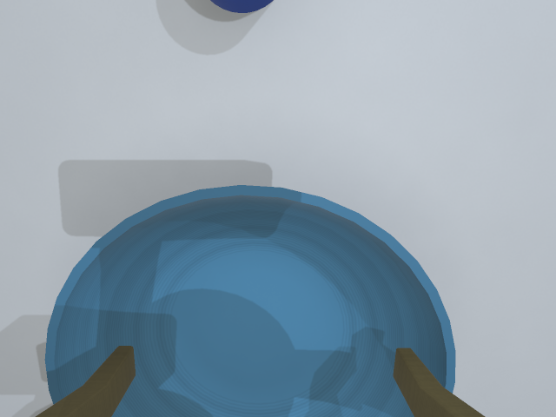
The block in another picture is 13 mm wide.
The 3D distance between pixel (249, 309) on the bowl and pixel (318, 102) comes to 89 mm.
